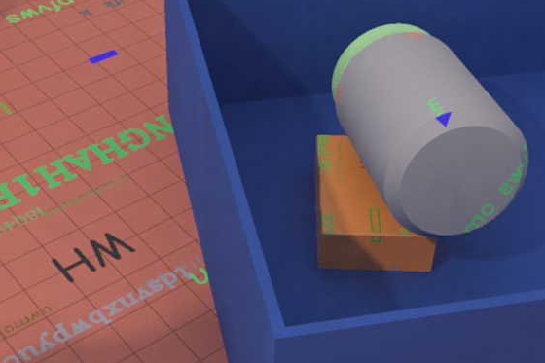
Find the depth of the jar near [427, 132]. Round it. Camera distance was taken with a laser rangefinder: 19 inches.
19 inches

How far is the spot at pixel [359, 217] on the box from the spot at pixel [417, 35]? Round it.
4 inches

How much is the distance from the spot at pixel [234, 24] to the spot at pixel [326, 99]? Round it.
3 inches

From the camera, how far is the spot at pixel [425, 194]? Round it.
20 inches

